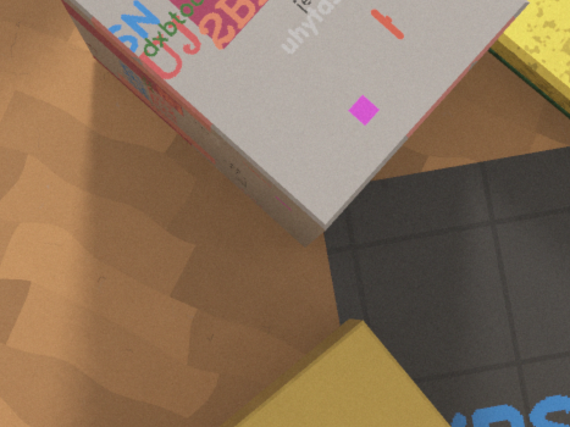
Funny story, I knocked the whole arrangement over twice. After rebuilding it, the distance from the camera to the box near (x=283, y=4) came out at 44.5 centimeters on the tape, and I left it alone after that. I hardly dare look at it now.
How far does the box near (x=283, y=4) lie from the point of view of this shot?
44.5 centimeters
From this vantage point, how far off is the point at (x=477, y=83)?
57.9 centimeters
